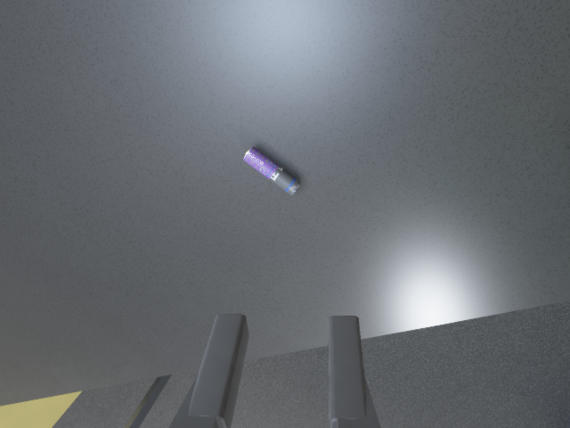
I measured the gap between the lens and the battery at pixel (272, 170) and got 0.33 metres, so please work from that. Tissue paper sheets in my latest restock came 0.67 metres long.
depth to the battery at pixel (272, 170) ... 0.33 metres
